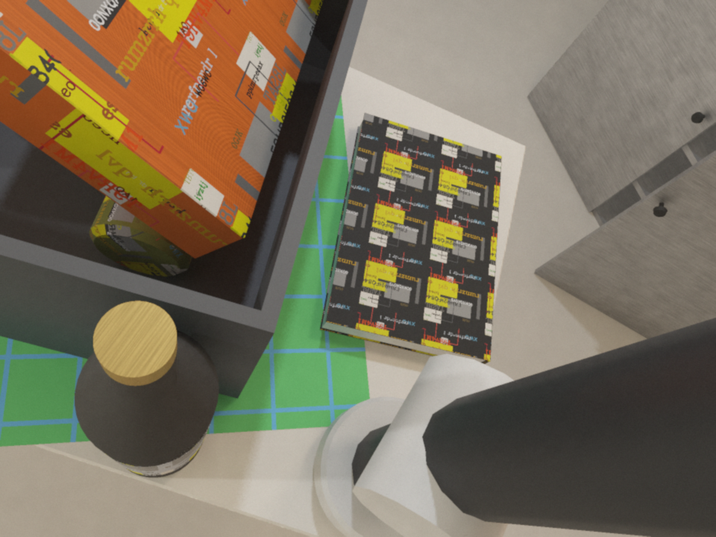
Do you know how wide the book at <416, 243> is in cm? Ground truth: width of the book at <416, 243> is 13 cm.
13 cm

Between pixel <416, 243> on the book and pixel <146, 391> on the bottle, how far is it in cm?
~29.2 cm

